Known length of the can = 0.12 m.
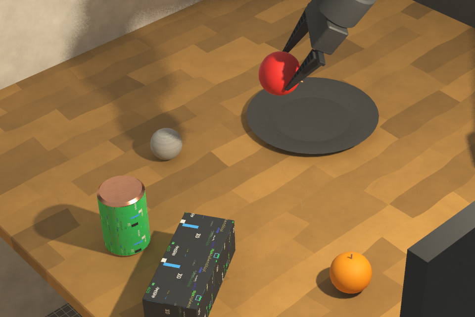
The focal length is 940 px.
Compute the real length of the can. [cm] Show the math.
Actual size = 12.0 cm (from the question)
No estimate is needed, so the answer is 12.0 cm.
